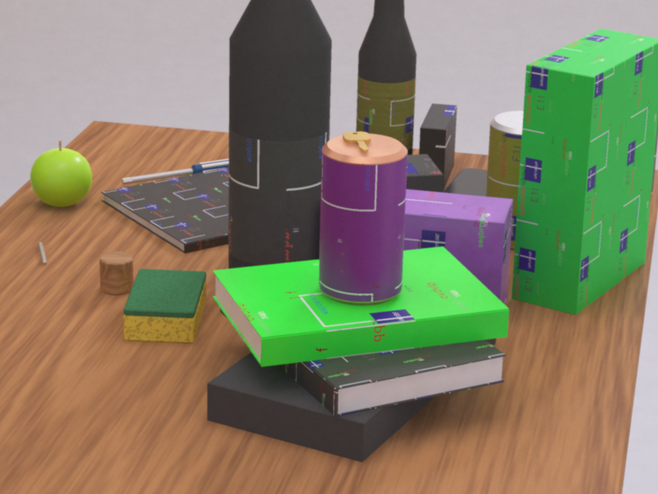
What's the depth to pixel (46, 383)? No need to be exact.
about 1.5 meters

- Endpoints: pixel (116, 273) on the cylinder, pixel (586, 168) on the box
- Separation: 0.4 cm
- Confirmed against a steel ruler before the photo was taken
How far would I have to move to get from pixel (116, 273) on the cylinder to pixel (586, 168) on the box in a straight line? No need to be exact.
I think there's been a mix-up: it looks like 0.4 meters, not 0.4 cm.

